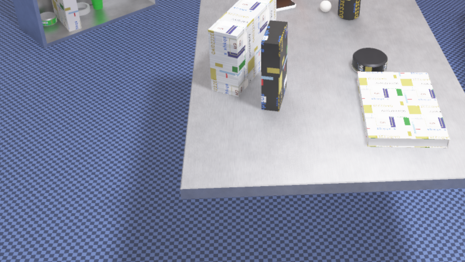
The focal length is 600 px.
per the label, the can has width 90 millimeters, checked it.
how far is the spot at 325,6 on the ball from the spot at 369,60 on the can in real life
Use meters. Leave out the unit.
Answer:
0.33
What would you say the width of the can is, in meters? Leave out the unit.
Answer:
0.09
